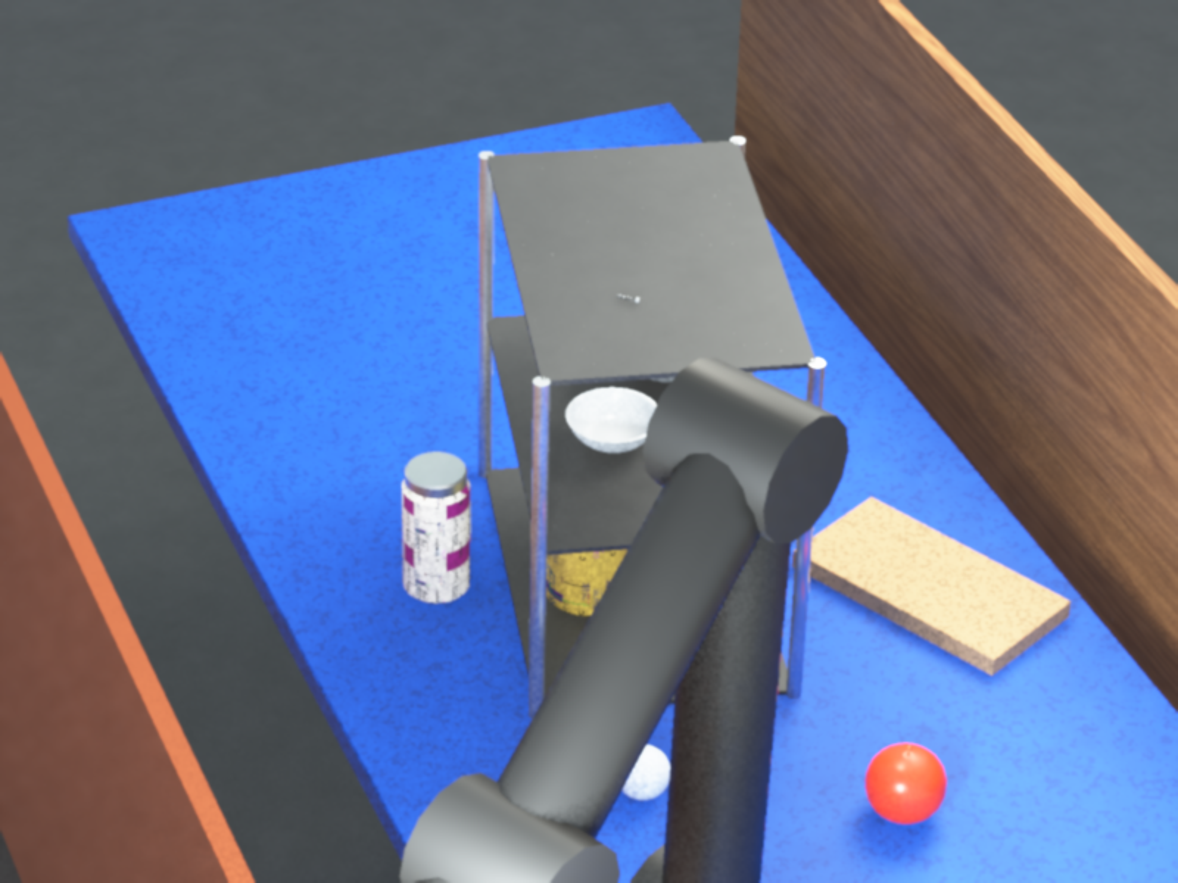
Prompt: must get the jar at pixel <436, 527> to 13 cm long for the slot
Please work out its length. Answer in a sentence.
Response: The span of the jar at pixel <436, 527> along its longest direction is 15 cm.

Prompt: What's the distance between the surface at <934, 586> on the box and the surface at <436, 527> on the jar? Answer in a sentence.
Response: The segment joining the surface at <934, 586> on the box and the surface at <436, 527> on the jar has a length of 50 cm.

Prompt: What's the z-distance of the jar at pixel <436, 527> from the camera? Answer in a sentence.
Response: The distance between the lens and the jar at pixel <436, 527> is 342 cm.

